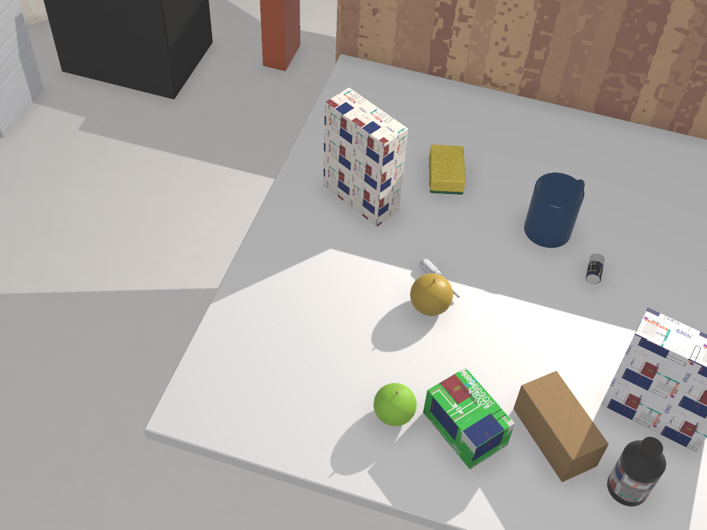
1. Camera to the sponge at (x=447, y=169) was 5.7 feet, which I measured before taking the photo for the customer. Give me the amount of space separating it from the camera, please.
It's 5.7 feet away.
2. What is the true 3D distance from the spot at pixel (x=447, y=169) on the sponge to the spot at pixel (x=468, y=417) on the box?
1.8 feet
